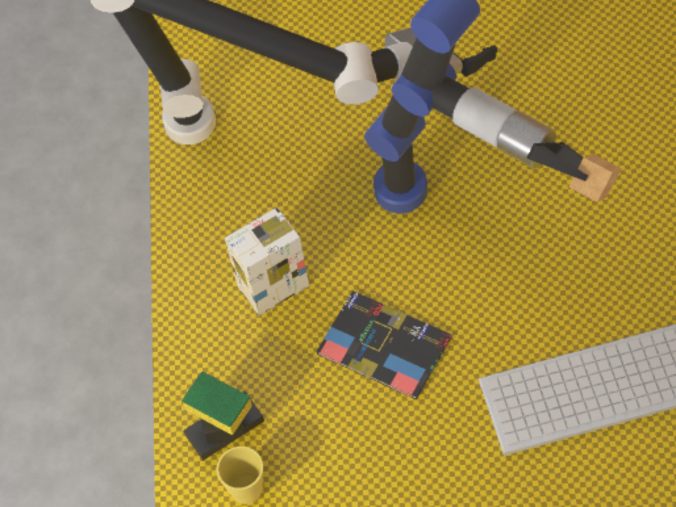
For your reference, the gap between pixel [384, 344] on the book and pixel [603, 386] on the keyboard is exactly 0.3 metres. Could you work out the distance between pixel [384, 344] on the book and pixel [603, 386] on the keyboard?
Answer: 0.3 metres
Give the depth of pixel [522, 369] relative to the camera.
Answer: about 2.6 metres
